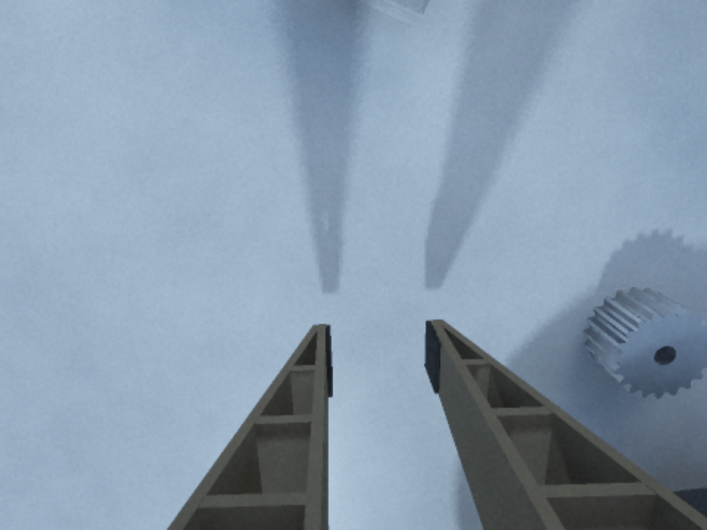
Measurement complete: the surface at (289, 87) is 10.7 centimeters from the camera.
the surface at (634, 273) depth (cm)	12.6
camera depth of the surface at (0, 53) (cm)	10.1
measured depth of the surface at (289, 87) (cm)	10.7
